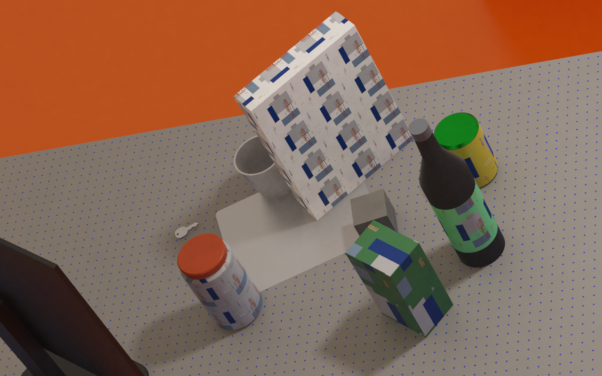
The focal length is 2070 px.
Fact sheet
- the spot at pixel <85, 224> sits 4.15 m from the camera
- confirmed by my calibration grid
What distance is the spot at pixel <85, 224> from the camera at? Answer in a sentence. The camera is separated from the spot at pixel <85, 224> by 4.15 m.
